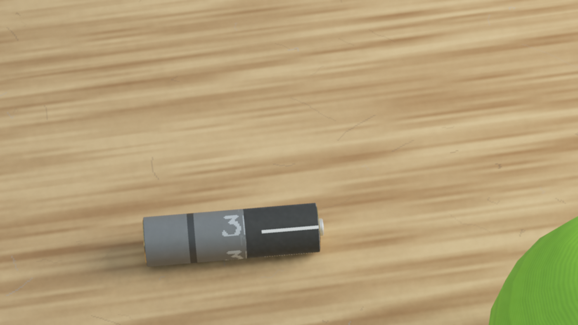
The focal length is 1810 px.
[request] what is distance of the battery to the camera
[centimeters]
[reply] 51.2 cm.
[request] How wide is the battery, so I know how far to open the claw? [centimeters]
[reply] 1.4 cm.
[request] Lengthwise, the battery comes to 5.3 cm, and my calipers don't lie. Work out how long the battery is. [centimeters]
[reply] 5.3 cm.
